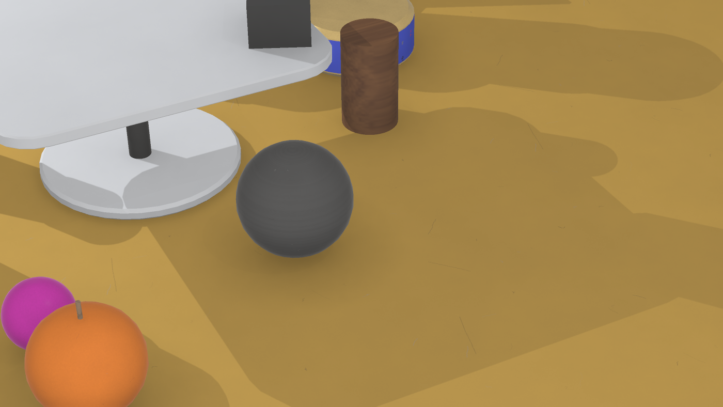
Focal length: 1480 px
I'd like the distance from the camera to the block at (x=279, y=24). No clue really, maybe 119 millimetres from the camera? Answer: around 854 millimetres
